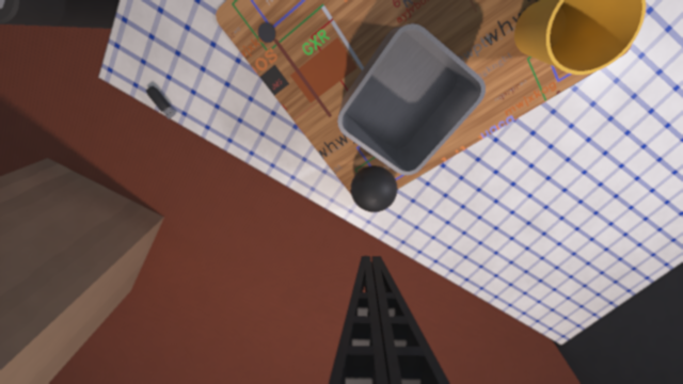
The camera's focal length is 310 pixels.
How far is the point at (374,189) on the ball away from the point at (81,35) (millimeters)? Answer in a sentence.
The direct distance between the point at (374,189) on the ball and the point at (81,35) works out to 1350 mm.

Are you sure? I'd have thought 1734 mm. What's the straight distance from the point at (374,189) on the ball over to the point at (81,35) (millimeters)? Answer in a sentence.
Going straight from the point at (374,189) on the ball to the point at (81,35) covers 1350 mm.

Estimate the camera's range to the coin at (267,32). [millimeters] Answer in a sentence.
The z-distance from the camera to the coin at (267,32) is 390 mm.

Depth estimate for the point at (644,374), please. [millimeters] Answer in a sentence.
Measured from the camera, the point at (644,374) is 489 mm away.

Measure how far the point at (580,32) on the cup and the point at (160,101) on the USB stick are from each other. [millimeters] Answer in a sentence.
From the point at (580,32) on the cup to the point at (160,101) on the USB stick it is 523 mm.

